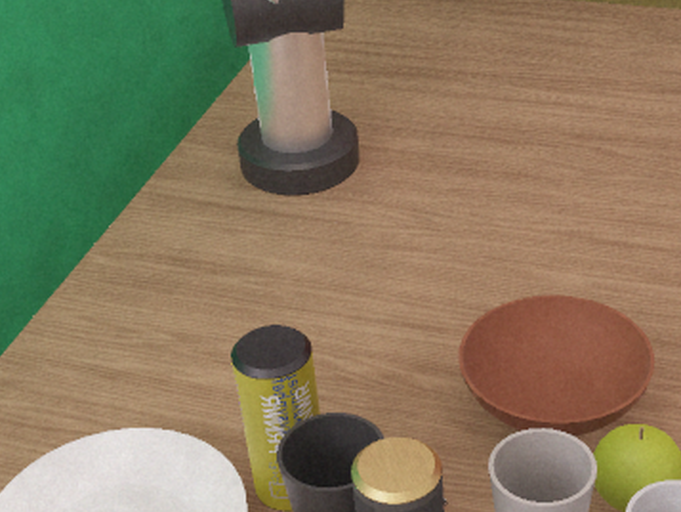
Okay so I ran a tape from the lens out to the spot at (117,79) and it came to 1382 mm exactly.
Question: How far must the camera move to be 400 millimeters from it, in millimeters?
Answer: That would be 982 millimeters.

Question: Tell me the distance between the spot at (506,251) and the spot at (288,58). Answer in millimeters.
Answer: It comes to 265 millimeters.

